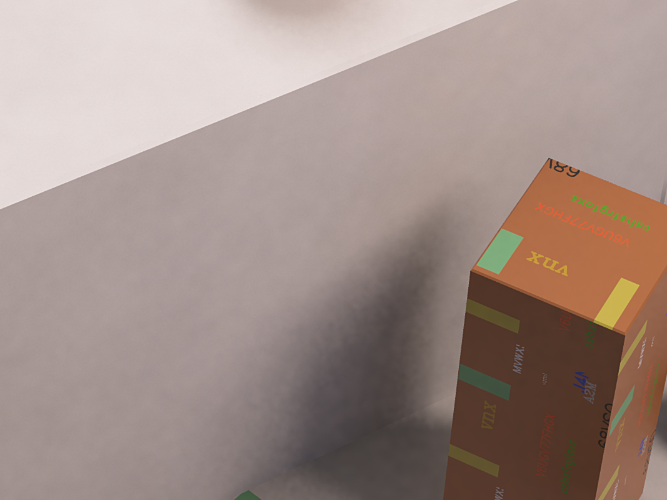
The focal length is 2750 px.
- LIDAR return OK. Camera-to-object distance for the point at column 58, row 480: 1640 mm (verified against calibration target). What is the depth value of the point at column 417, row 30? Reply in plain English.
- 1558 mm from the camera.
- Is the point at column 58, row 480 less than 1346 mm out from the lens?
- No
